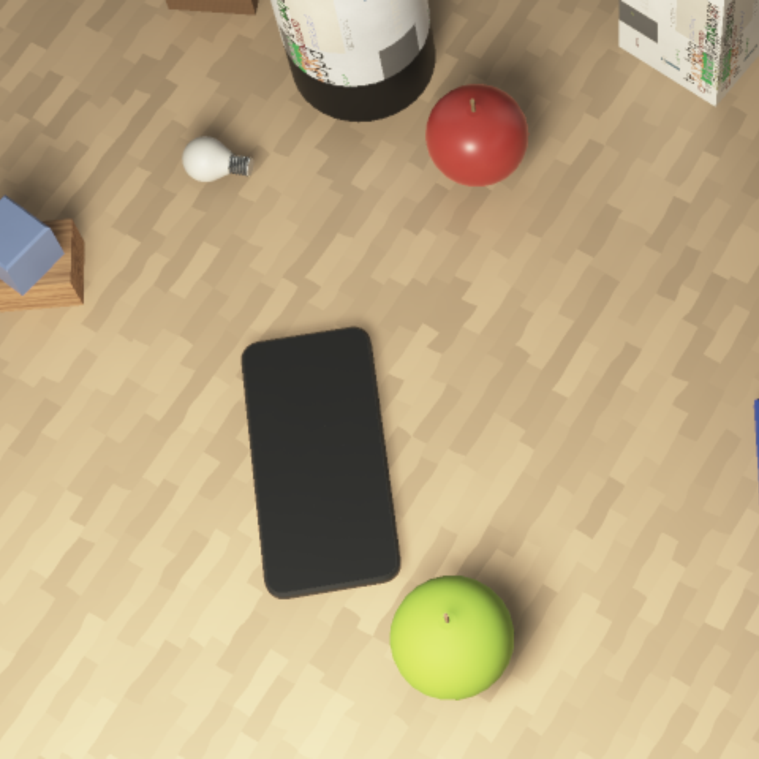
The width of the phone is 0.073 metres.
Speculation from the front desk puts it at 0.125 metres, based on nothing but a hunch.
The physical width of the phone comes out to 0.073 metres.
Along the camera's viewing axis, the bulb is 1.127 metres out.
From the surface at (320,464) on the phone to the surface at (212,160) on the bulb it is 0.197 metres.
